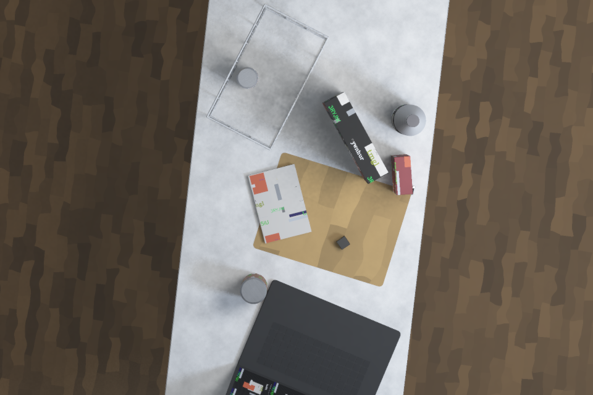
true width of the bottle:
0.09 m.
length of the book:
0.17 m.
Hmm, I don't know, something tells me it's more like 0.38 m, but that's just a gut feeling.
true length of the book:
0.17 m.
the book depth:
5.07 m.
